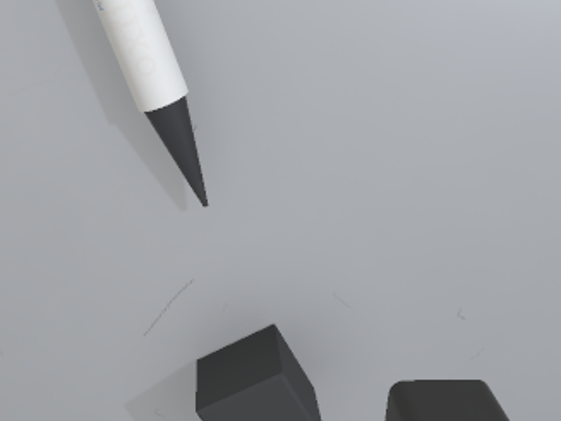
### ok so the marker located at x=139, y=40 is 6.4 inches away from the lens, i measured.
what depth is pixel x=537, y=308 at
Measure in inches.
~8.5 inches

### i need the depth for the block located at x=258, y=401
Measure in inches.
~7.4 inches

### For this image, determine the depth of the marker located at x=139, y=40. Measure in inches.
6.4 inches

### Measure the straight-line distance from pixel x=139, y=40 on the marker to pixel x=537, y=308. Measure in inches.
~5.4 inches

